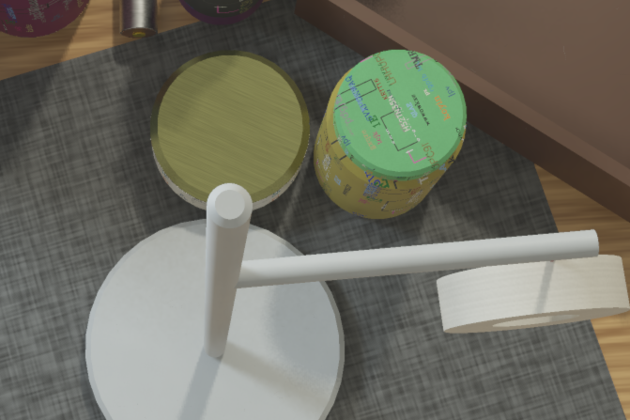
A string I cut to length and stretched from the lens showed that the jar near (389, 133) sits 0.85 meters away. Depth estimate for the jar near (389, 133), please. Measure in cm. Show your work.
Distance = 85.0 cm (your figure)
So the depth is 85.0 cm.
